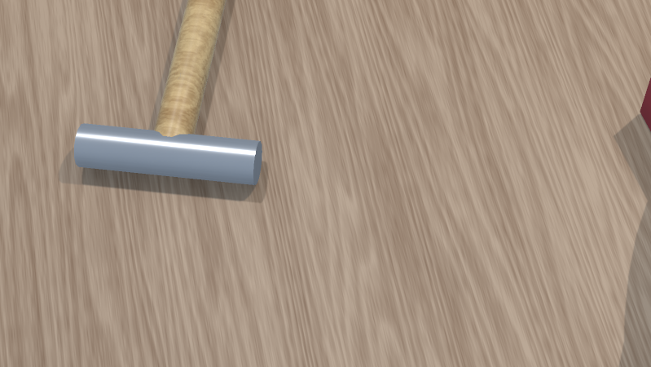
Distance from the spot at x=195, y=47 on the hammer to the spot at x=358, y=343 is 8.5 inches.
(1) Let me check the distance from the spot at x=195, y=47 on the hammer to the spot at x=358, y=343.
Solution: 8.5 inches.
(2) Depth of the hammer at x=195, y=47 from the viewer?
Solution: Approximately 30.3 inches.
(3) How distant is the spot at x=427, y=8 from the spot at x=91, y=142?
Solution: Approximately 9.3 inches.
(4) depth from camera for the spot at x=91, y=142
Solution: Approximately 29 inches.
